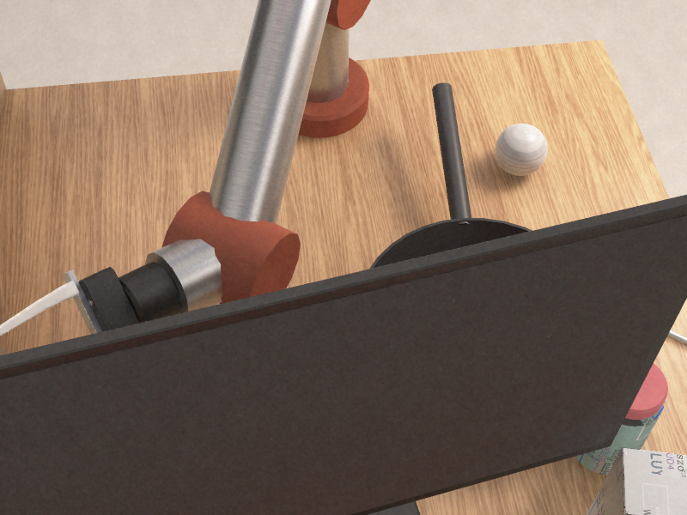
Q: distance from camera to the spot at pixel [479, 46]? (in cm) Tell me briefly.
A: Somewhere near 231.5 cm.
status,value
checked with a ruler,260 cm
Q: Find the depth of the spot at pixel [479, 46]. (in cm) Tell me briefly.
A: 260 cm.
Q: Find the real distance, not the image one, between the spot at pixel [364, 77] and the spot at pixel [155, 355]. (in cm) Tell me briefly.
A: It comes to 78.6 cm.
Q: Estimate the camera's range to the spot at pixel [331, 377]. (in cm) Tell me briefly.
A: The camera is 66.2 cm from the spot at pixel [331, 377].
